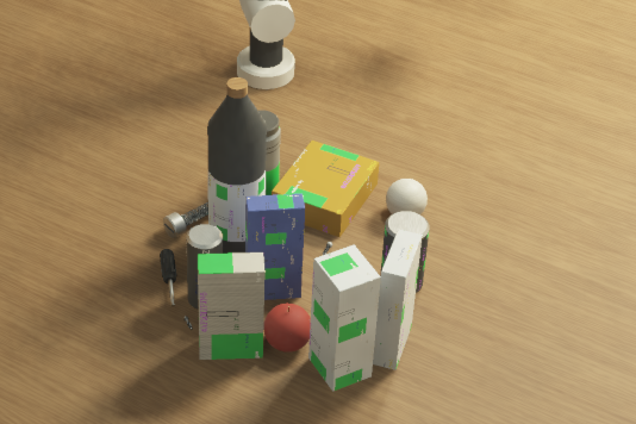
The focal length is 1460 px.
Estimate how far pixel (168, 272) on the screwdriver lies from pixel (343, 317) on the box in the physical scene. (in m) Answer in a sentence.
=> The straight-line distance between pixel (343, 317) on the box and pixel (168, 272) on the screwdriver is 0.35 metres.
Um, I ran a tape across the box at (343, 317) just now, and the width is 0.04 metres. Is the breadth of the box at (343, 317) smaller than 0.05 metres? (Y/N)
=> Y
